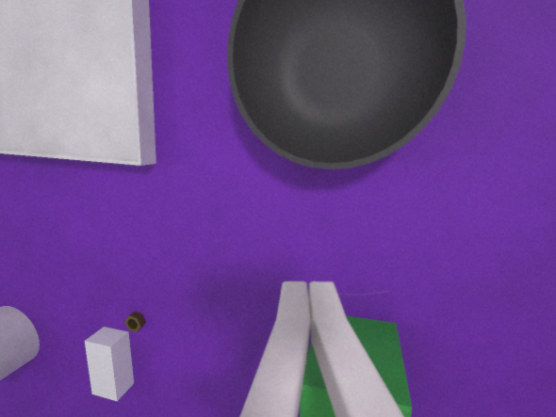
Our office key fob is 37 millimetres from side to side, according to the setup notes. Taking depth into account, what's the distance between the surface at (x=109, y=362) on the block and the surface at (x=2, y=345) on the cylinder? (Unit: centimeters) 10.2 cm
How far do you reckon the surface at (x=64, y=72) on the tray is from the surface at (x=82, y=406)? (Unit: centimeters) 29.2 cm
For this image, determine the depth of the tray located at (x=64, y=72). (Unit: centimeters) 20.7 cm
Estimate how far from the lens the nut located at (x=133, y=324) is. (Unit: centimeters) 24 cm
